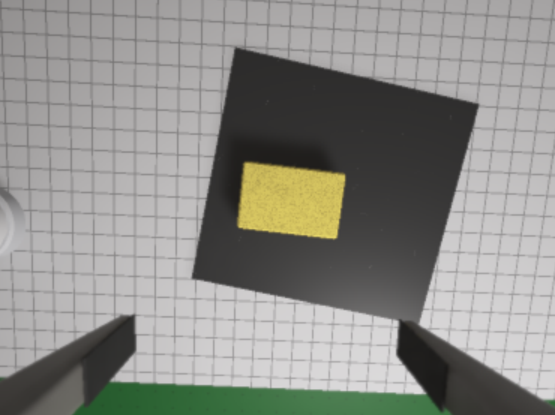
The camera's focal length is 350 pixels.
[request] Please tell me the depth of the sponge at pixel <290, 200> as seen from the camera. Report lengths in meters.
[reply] 0.388 m
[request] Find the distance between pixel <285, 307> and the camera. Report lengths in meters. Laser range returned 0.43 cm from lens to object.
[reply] It looks closer to 0.431 m, so I'd double-check that 0.43 cm.
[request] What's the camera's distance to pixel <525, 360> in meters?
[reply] 0.44 m
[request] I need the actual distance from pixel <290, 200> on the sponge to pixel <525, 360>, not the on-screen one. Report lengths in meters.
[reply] 0.379 m
